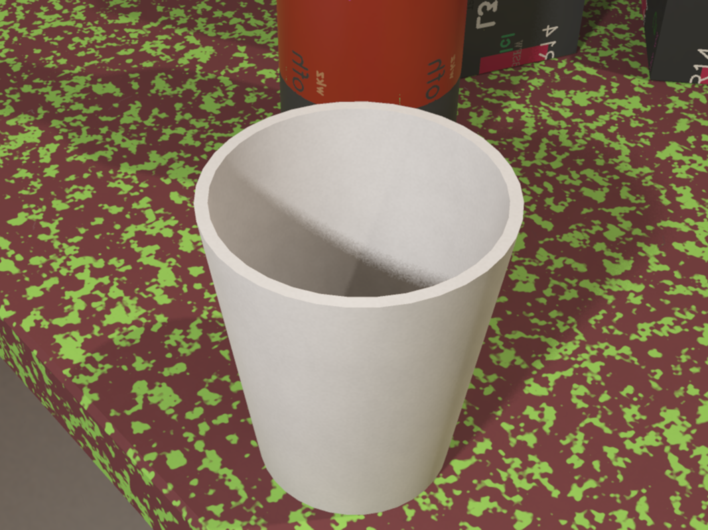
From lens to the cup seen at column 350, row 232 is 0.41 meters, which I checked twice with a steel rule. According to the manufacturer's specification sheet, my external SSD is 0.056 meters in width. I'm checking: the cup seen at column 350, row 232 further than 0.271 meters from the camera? Yes.
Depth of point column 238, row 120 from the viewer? 0.577 meters.
